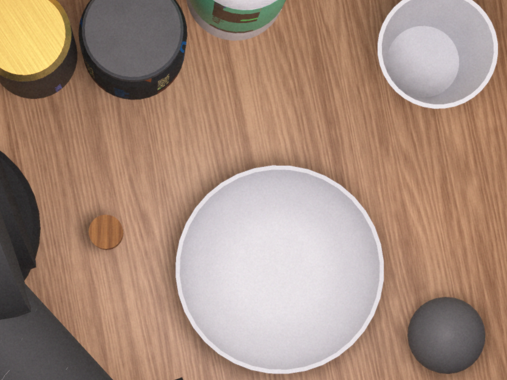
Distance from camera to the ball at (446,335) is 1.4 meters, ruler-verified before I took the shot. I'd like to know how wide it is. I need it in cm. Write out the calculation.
Depth = 140.0 cm, as given
Opposite edges: (419, 362), (473, 308)
Size in pixels = √((473 - 419)² + (362 - 308)²) = 76 px
Focal length ≈ 1890 px
Physical size = depth × size in pixels / focal length = 140.0 × 76 / 1890 = 5.6 cm
